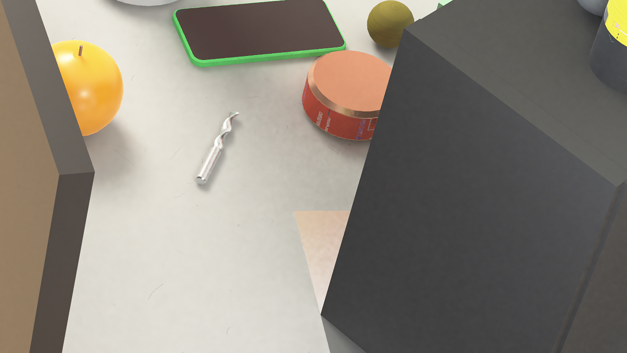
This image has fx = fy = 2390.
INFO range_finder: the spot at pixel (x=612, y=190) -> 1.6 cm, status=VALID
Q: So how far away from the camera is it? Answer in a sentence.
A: That 1.6 cm doesn't fit this picture. I'd estimate 1.62 meters.
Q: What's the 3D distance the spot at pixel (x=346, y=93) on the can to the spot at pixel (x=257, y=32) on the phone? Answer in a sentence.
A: It comes to 0.12 meters.
